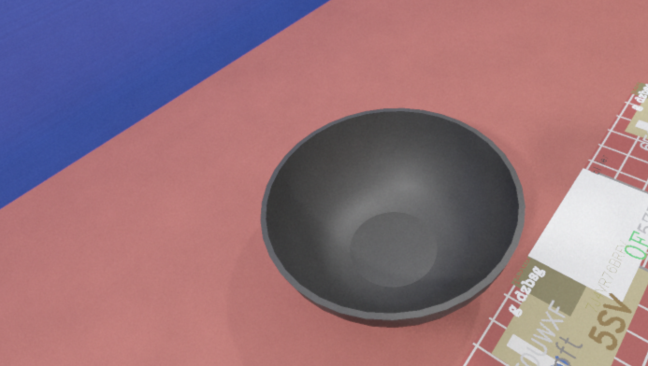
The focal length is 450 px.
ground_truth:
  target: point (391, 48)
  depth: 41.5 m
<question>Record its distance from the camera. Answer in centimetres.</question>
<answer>I think there's been a mix-up: it looks like 41.5 cm, not 41.5 m.</answer>
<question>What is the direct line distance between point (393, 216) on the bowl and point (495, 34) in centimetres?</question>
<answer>About 22.6 cm</answer>
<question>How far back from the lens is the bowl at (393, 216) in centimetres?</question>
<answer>About 28.8 cm</answer>
